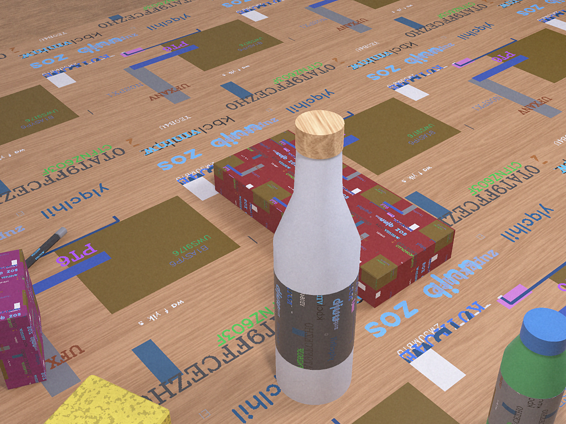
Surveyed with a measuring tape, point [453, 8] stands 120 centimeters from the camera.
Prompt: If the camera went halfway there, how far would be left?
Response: Going by the figure you gave, it's 60 centimeters.

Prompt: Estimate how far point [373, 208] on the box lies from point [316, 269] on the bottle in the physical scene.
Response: It comes to 23.7 centimeters.

